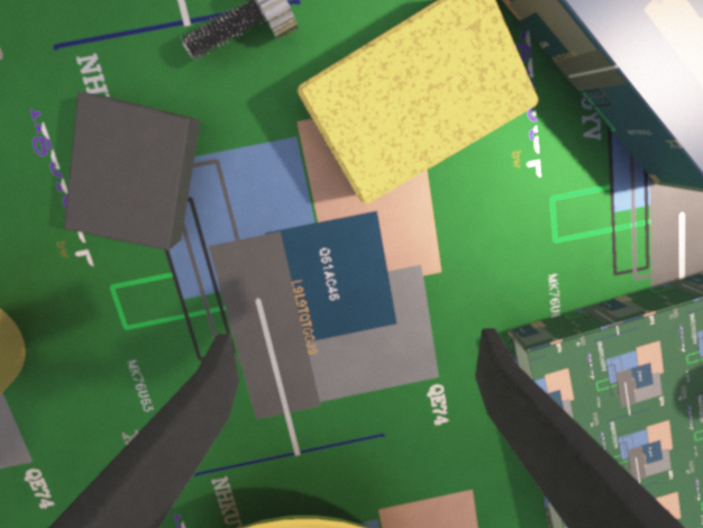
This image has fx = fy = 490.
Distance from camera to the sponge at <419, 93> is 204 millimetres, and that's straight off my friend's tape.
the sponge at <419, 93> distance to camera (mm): 204
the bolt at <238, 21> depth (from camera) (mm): 206
